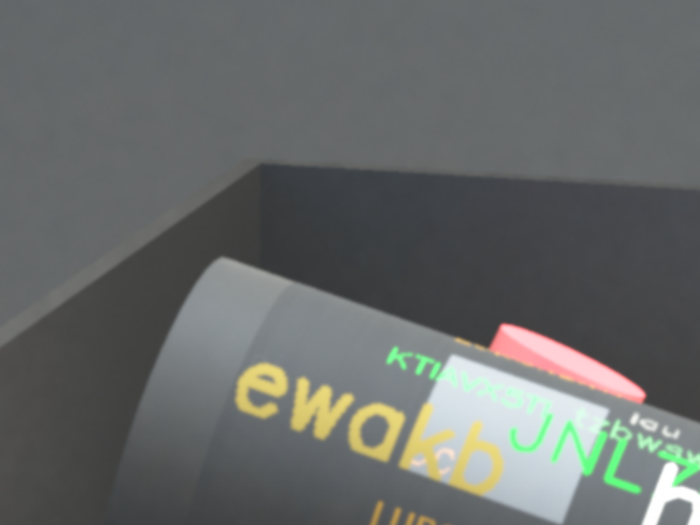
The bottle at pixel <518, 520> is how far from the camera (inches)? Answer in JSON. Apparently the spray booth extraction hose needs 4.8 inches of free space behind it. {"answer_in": 25.9}
